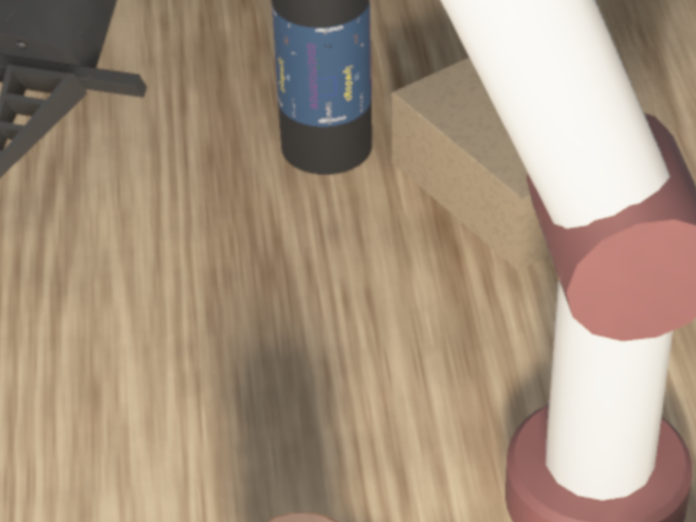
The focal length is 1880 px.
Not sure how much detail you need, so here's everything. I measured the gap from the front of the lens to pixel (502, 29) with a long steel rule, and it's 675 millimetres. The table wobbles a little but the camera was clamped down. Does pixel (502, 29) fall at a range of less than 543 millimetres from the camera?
nope
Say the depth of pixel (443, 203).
1061 millimetres
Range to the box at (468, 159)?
1017 millimetres
